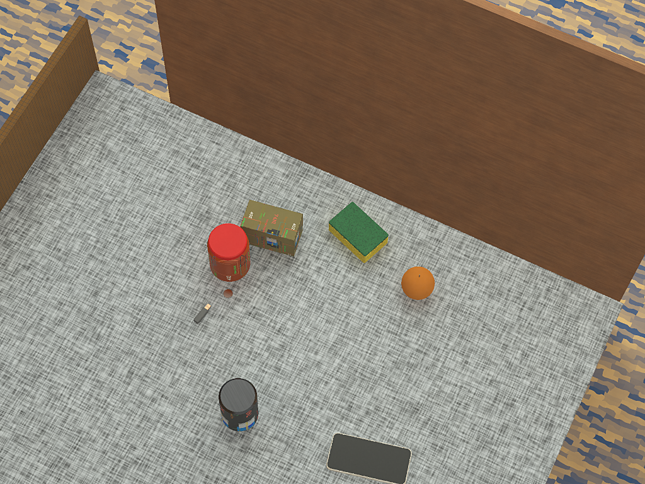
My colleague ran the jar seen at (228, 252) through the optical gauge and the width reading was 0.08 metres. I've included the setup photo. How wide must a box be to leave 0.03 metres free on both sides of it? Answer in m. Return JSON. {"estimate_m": 0.14}
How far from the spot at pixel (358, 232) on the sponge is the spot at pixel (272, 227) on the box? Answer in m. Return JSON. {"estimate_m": 0.18}
